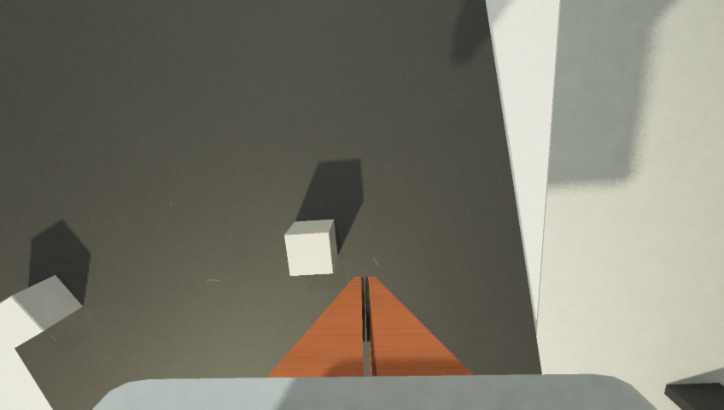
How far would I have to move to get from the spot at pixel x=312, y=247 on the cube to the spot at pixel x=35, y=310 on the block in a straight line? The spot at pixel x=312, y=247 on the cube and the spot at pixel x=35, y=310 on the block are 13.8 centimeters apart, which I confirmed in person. I get 13.8 centimeters.
